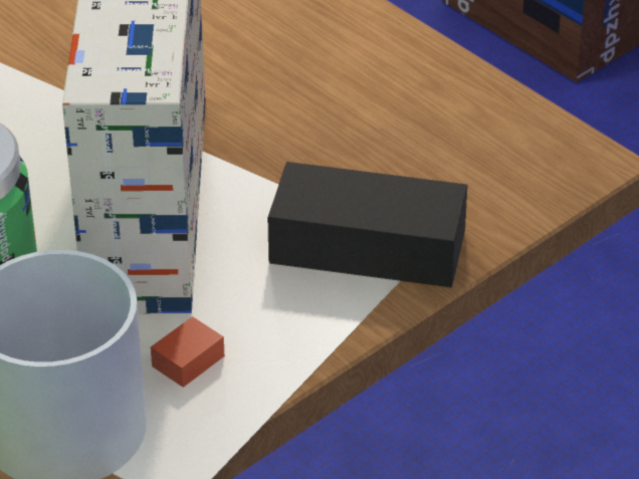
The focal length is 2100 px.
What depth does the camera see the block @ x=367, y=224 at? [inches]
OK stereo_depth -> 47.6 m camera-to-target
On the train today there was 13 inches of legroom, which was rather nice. I think there's been a mix-up: it looks like 47.6 inches, not 47.6 m.
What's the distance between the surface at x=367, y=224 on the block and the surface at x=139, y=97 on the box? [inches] 6.7 inches
